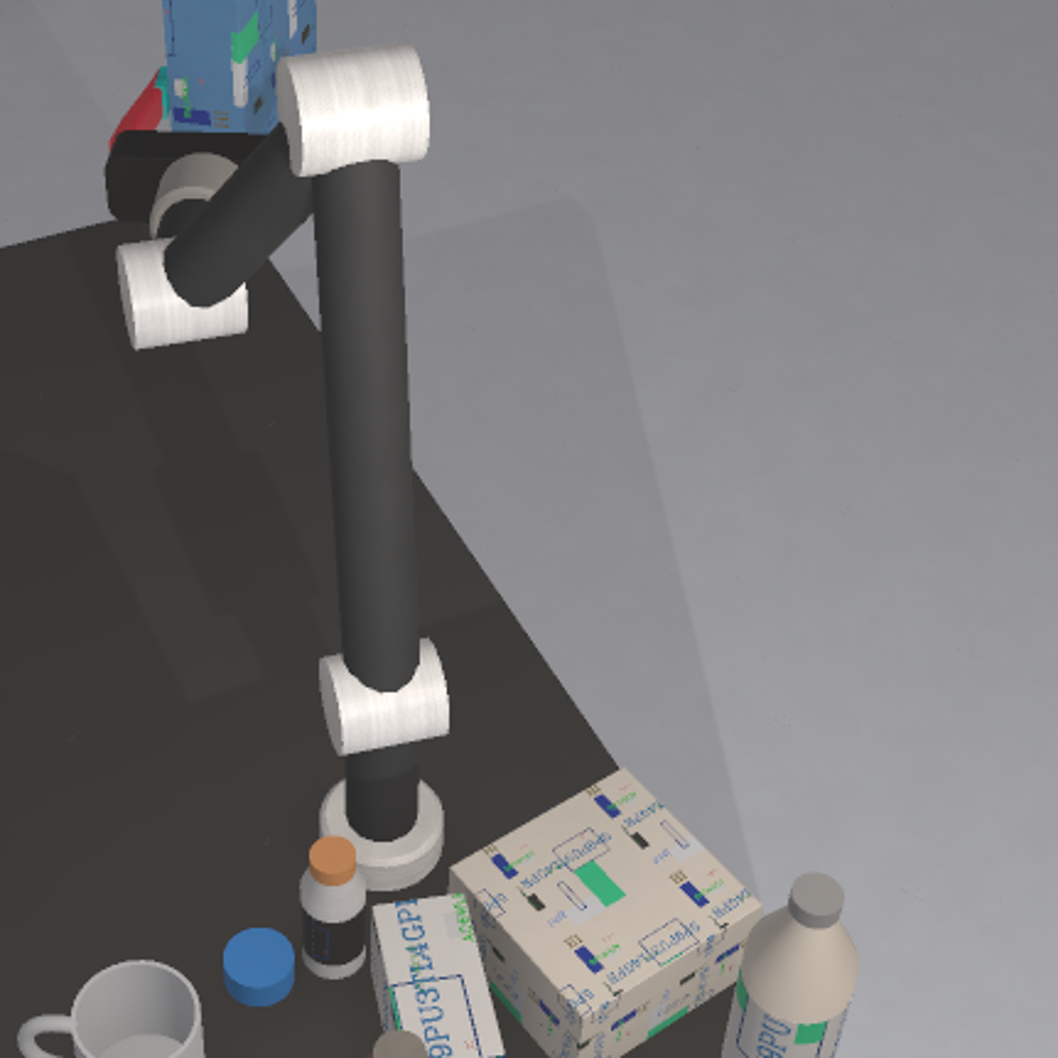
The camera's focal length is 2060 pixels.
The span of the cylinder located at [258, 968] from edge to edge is 0.04 m.
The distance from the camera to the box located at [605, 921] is 1.3 m.
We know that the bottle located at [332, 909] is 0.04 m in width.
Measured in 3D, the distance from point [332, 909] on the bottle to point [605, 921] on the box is 0.17 m.
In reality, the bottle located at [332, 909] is 0.04 m wide.
